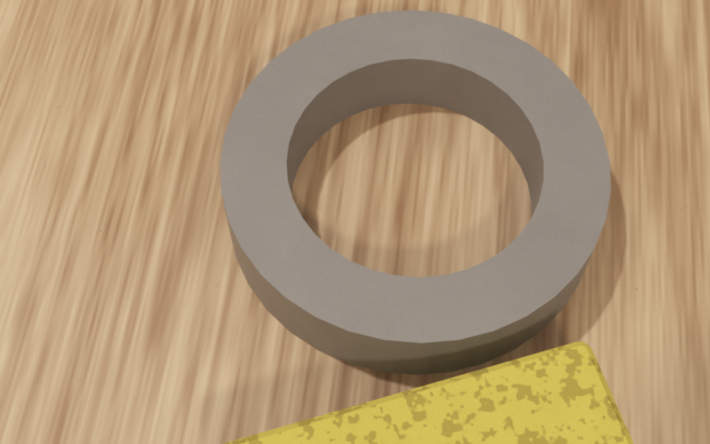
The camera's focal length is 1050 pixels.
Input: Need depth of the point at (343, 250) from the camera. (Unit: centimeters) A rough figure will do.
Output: 32
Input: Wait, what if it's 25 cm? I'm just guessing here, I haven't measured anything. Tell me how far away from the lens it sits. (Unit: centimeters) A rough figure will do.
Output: 32
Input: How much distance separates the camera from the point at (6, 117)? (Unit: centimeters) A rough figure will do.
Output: 35
